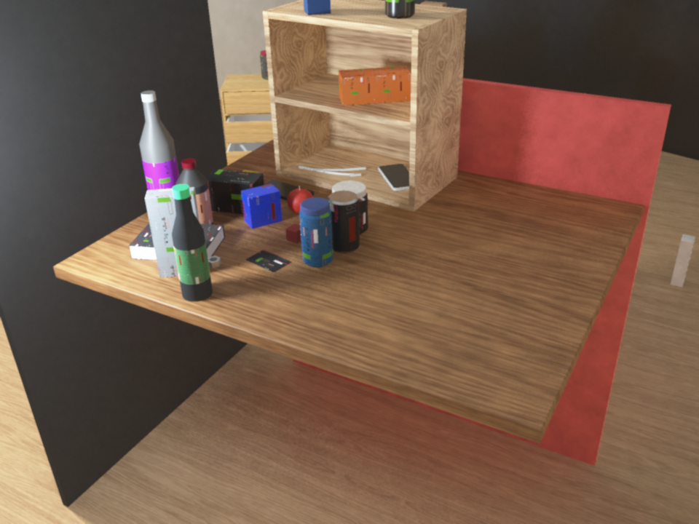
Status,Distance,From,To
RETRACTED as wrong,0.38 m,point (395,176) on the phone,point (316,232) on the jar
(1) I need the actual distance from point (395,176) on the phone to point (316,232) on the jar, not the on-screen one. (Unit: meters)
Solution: about 0.45 m
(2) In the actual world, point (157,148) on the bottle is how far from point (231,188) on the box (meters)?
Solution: about 0.19 m
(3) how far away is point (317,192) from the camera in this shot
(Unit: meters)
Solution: about 1.82 m
